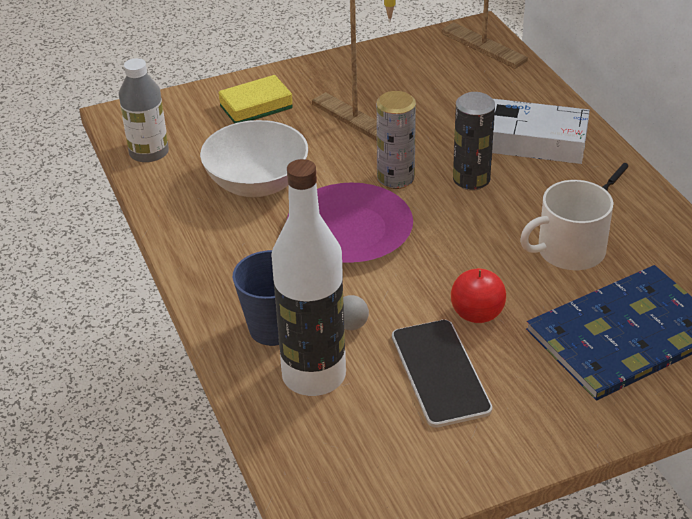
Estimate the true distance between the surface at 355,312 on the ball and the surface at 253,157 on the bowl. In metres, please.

Around 0.39 m.

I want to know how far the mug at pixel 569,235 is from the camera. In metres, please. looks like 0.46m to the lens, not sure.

The mug at pixel 569,235 sits about 1.53 m away.

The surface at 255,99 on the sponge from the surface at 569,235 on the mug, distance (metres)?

The distance is about 0.56 m.

